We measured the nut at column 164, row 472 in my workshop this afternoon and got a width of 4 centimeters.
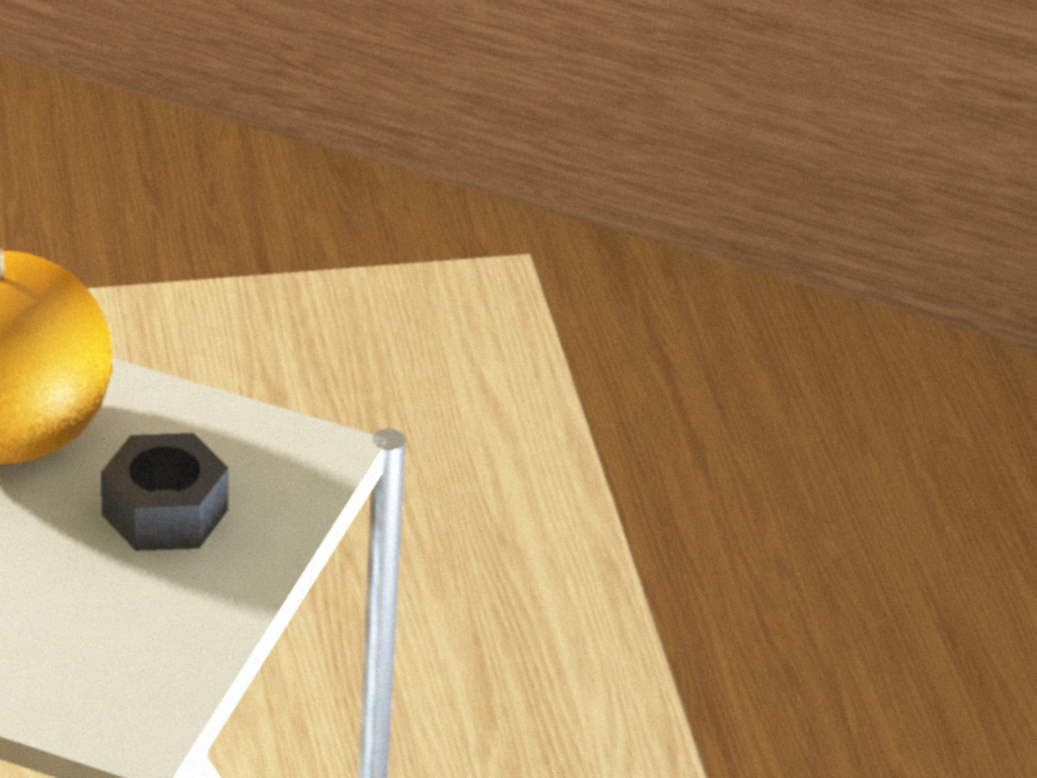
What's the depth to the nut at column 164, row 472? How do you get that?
Actual size = 4.0 cm (your figure)
Edges: (100, 494), (226, 489)
Size in pixels = √((226 - 100)² + (494 - 489)²) = 126 px
Focal length ≈ 3310 px
Distance from the camera = focal length × actual size / size in pixels = 3310 × 4.0 / 126 = 105.1 cm
